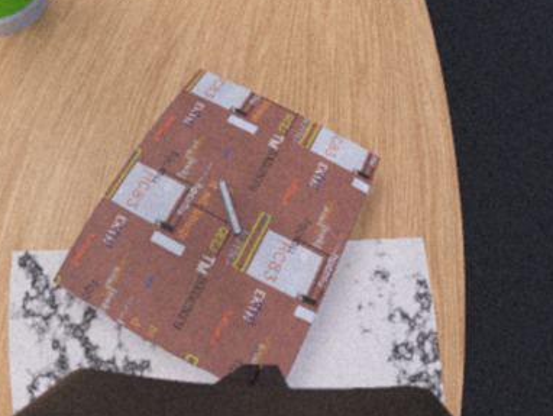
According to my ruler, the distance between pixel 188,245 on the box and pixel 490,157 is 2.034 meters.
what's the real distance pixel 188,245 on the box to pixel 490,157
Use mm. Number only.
2034
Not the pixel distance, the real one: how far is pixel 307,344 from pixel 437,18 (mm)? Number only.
2721
